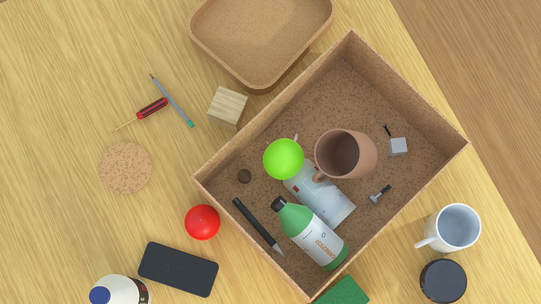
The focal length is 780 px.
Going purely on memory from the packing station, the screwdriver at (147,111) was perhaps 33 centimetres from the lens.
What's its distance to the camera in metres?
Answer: 1.55 metres
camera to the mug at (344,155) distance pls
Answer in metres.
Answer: 1.49 metres
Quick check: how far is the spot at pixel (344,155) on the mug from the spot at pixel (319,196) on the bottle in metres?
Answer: 0.09 metres
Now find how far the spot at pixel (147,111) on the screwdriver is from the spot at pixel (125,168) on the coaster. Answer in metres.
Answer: 0.12 metres
